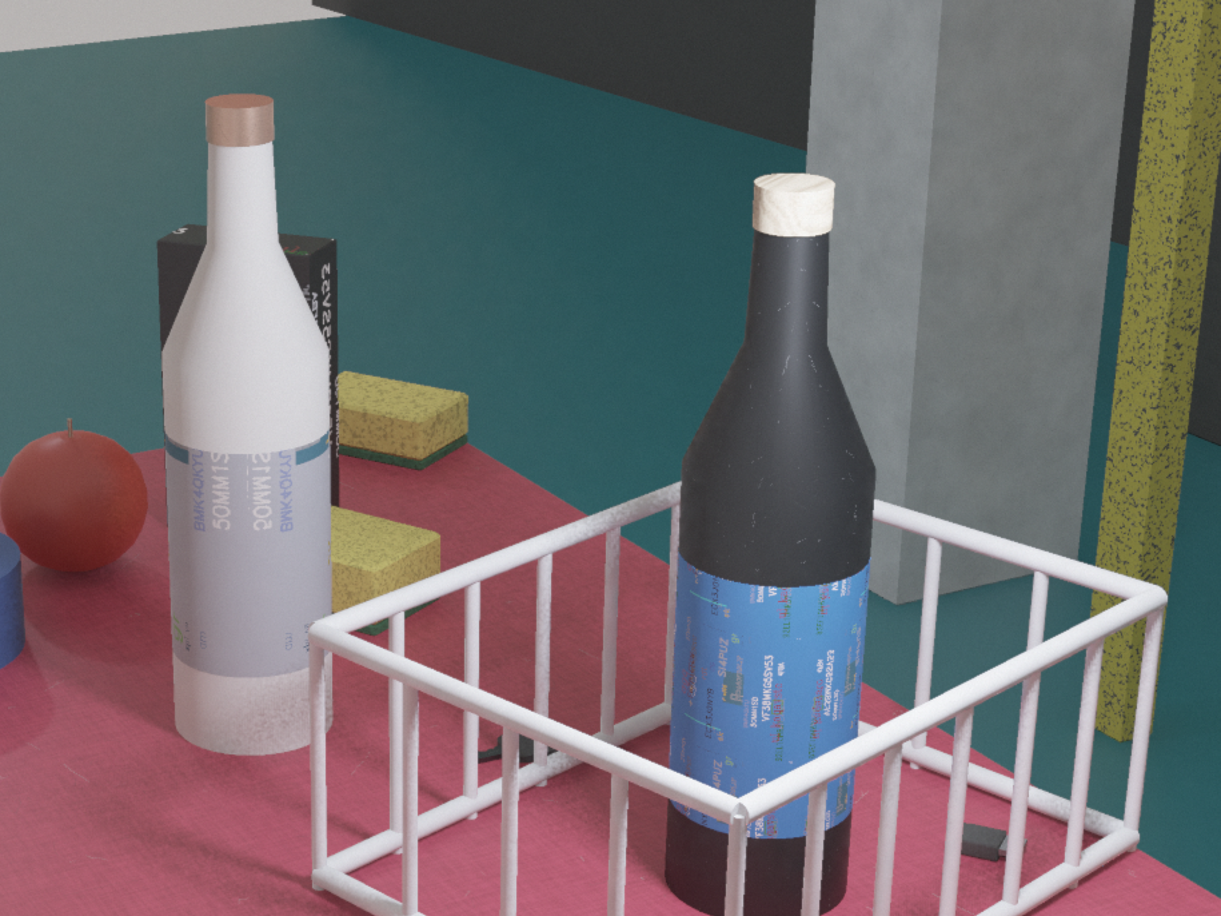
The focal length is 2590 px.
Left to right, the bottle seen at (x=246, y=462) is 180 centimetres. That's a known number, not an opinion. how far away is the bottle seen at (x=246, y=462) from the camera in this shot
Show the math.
180 centimetres can't be right, so I'll go by the picture.
Physical span ≈ 7.4 cm
Edge pixels: (164, 427), (328, 421)
Apparent span = √((328 - 164)² + (427 - 421)²) = 164 px
Depth = focal length × physical span / apparent span = 2590 × 7.4 / 164 = 116.9 cm
